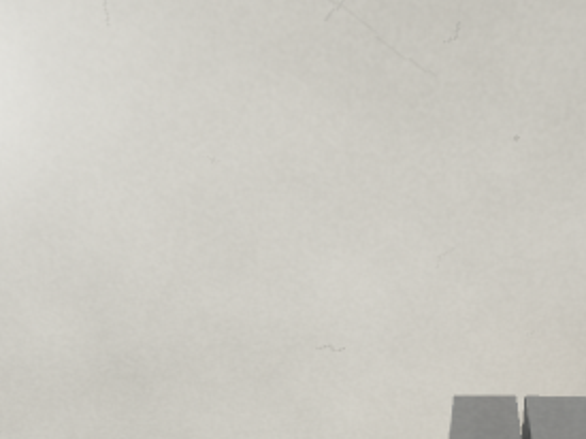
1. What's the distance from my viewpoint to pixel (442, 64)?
4.1 inches
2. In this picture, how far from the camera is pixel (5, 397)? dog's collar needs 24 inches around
5.3 inches
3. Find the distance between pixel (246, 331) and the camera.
4.9 inches
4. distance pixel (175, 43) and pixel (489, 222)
1.8 inches
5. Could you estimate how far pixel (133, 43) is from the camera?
4.3 inches
